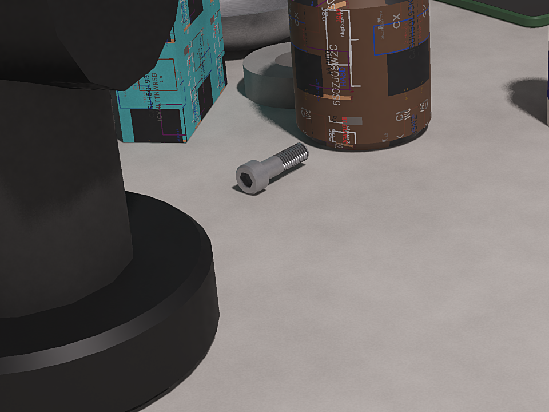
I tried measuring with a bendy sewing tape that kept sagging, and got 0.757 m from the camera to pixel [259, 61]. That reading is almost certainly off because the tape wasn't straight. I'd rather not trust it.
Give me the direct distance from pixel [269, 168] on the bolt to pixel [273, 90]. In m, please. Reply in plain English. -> About 0.113 m apart.
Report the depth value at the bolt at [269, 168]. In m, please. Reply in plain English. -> It's roughly 0.561 m from the lens.
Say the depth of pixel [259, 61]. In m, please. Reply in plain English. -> Roughly 0.687 m from the viewpoint.
